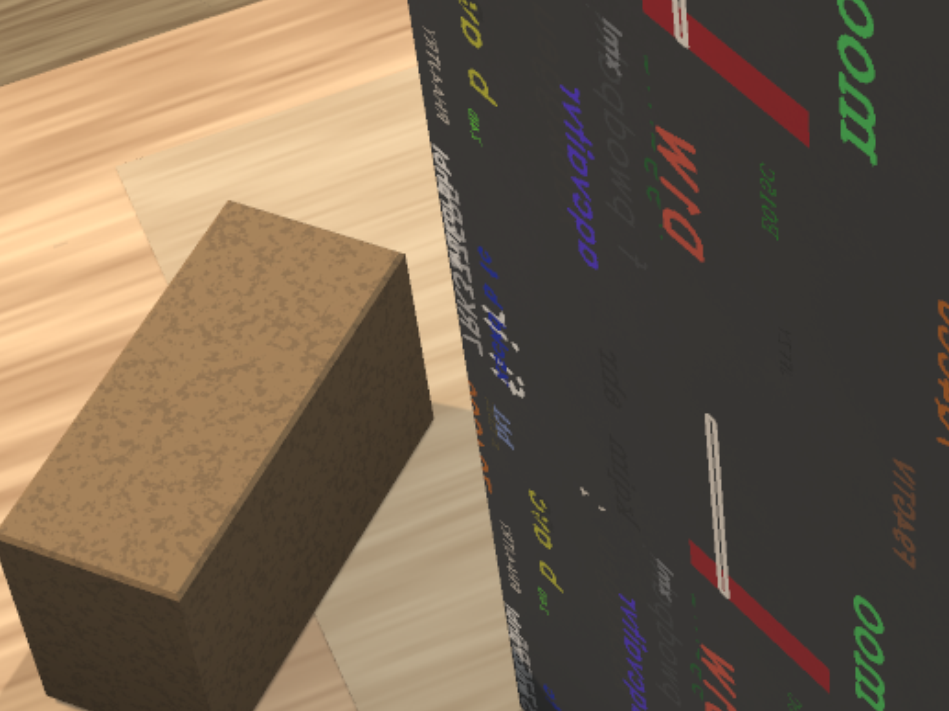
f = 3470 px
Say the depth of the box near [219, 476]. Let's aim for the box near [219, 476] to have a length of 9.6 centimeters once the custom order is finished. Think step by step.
Actual size ≈ 9.3 cm
Opposite edges: (72, 704), (359, 241)
Size in pixels = sqrt((359 - 72)^2 + (704 - 241)^2) = 545 px
Depth = focal length * actual size / size in pixels = 3470 * 9.3 / 545 = 59.2 cm
